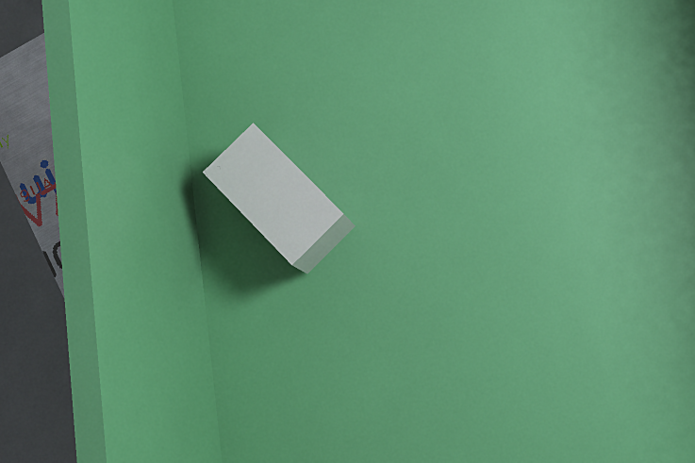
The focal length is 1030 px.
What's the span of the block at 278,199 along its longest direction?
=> 0.08 m
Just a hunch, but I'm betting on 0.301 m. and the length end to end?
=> 0.08 m
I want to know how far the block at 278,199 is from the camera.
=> 0.558 m
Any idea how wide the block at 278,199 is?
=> 0.039 m
